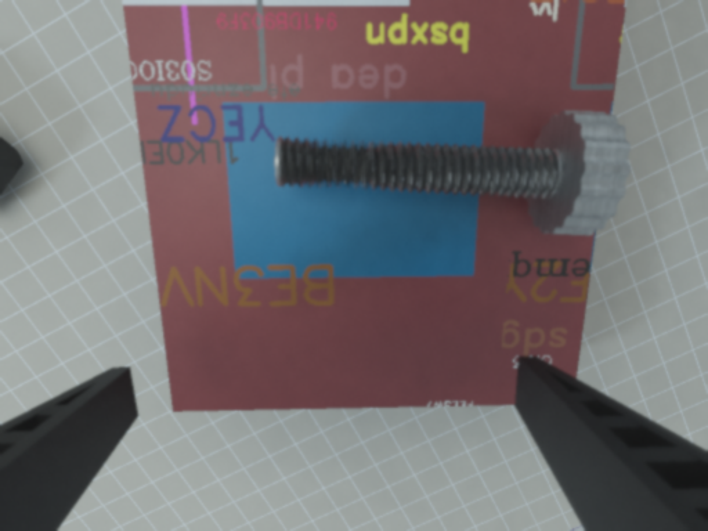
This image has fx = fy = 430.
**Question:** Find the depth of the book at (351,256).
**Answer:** 12.2 centimeters or so.

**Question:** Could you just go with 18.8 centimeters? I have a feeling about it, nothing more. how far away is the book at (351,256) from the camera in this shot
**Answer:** It's 12.2 centimeters away.

